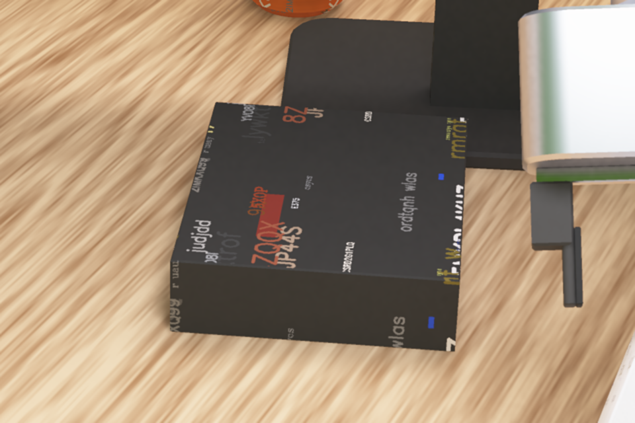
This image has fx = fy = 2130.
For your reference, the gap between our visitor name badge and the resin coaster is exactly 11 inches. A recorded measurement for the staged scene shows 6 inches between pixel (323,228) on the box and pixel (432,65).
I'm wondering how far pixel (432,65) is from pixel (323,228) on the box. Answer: It's 6 inches, as stated.
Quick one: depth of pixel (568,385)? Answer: The camera is 28.7 inches from pixel (568,385).
